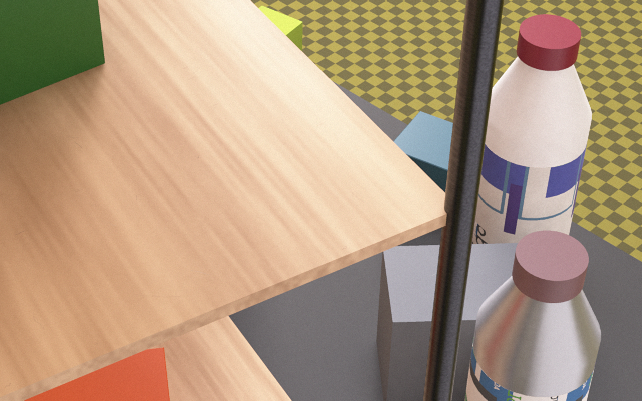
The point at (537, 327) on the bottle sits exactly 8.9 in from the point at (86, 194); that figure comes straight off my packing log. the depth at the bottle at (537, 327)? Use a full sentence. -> The camera sees the bottle at (537, 327) at a depth of 23.4 in.
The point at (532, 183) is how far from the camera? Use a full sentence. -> The point at (532, 183) has a depth from the camera of 28.8 in.
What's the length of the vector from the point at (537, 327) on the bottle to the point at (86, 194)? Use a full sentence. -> Measured in 3D, the distance from the point at (537, 327) on the bottle to the point at (86, 194) is 8.9 in.
